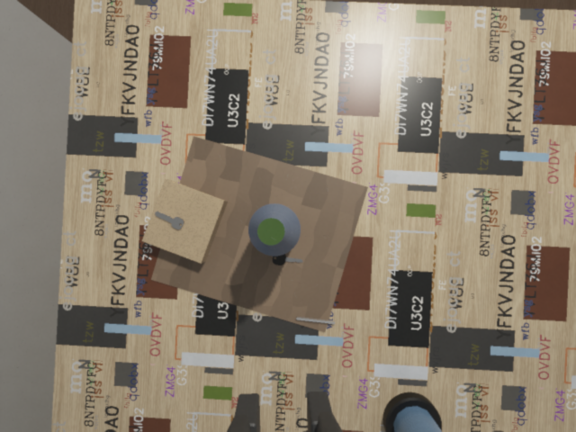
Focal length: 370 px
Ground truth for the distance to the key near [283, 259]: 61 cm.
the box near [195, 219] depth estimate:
58.5 cm
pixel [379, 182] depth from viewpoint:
61.2 cm
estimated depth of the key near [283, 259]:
61 cm
